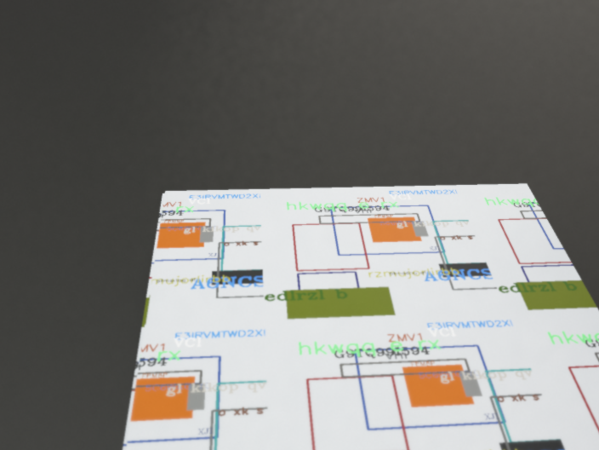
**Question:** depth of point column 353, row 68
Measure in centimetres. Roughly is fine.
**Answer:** 42 centimetres

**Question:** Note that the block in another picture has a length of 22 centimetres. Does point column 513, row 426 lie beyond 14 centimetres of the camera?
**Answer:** Yes

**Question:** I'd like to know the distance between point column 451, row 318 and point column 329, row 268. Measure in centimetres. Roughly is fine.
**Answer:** 4 centimetres

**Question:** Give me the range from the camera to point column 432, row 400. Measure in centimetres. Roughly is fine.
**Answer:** 20 centimetres

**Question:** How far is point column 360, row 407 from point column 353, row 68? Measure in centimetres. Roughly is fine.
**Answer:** 26 centimetres

